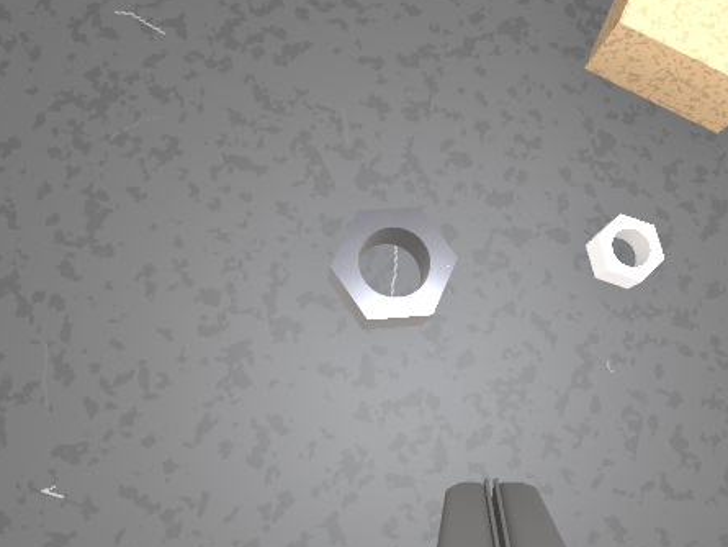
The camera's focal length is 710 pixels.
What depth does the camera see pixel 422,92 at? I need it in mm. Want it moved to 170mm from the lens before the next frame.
236mm
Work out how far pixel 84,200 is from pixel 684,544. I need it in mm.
206mm
